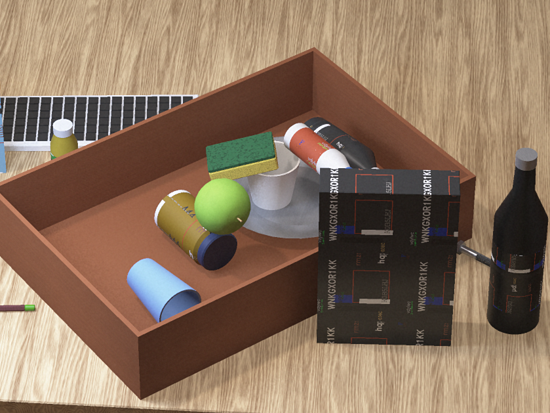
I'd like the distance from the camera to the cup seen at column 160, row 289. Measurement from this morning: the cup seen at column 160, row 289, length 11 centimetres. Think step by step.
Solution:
Physical size = 11.0 cm (given)
Endpoints: (141, 260), (180, 311)
Size in the image = sqrt((180 - 141)**2 + (311 - 260)**2) = 64 px
Focal length ~ 2490 px
Distance = focal length * physical size / size in the image = 2490 * 11.0 / 64 = 428.0 cm
